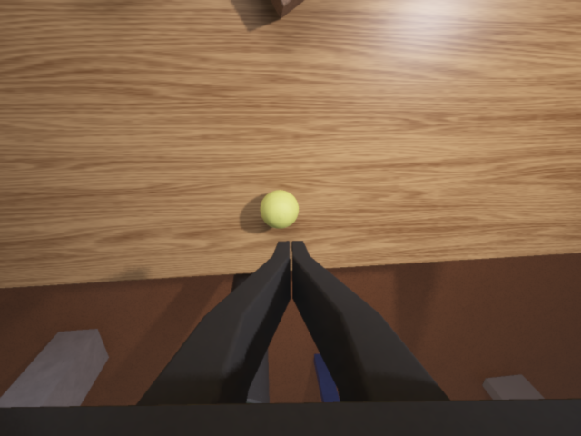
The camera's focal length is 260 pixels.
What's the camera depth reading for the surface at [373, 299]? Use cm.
139 cm.

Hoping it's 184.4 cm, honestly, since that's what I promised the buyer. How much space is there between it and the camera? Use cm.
139 cm.

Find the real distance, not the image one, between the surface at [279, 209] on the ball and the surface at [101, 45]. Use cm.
20.2 cm.

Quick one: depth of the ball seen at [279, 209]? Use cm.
25.2 cm.

